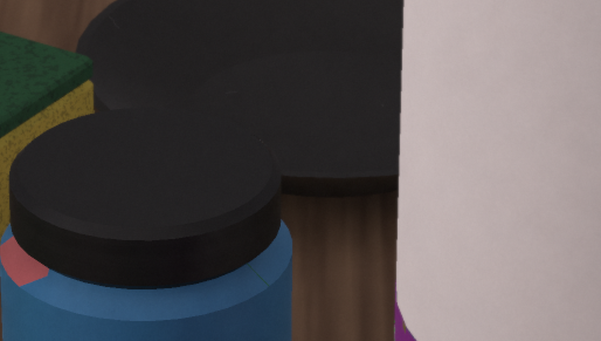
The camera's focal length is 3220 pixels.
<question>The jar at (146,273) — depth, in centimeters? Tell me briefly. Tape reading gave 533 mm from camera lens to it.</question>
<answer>Depth: 53.3 centimetres.</answer>
